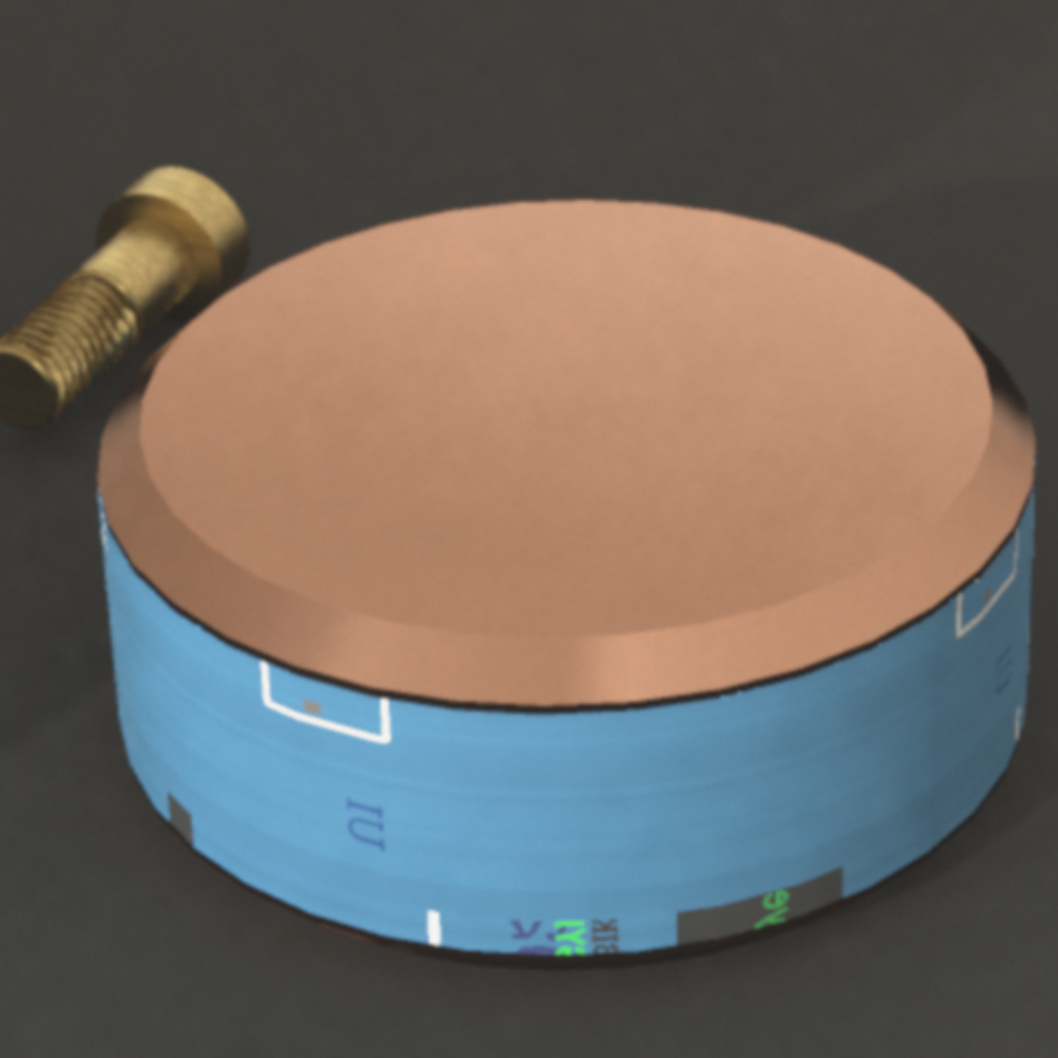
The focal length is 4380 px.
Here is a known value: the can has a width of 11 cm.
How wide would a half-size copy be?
5.5 cm
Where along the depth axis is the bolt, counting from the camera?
~62 cm
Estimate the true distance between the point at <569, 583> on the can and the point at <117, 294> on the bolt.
~14.6 cm
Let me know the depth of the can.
~49.7 cm
